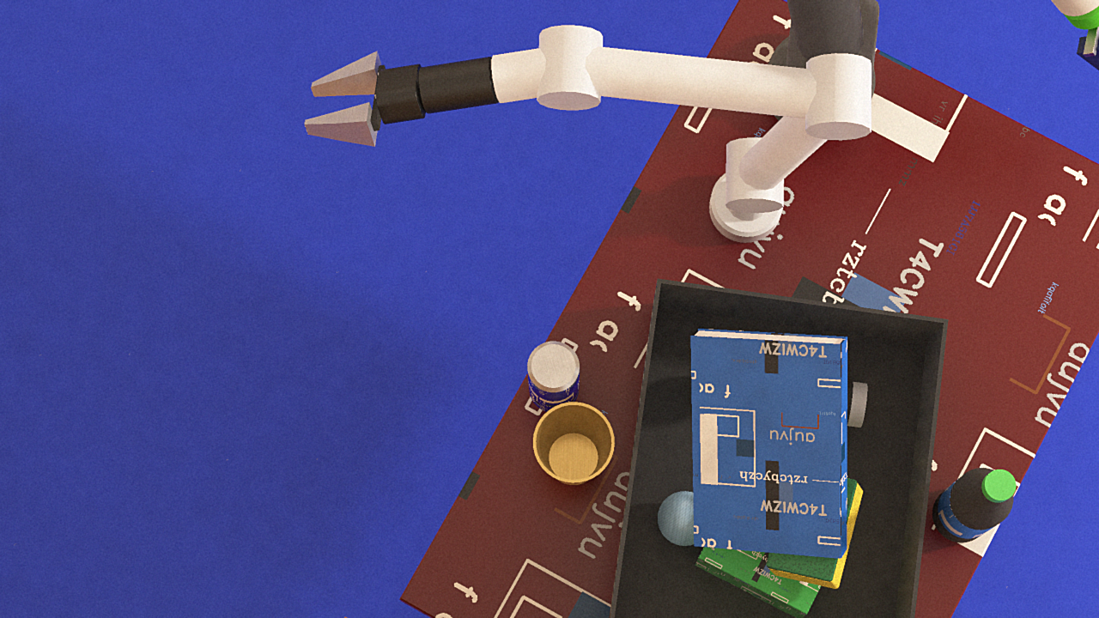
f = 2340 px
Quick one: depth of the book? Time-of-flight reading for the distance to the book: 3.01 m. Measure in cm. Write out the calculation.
Distance ≈ 301.0 cm (your figure)
So the depth is 301.0 cm.
